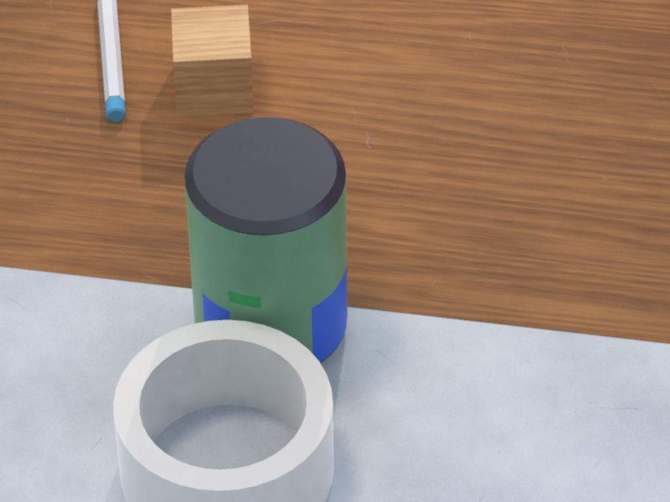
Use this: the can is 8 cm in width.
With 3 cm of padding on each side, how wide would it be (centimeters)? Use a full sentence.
Going by the figure you gave, it's 14 cm.
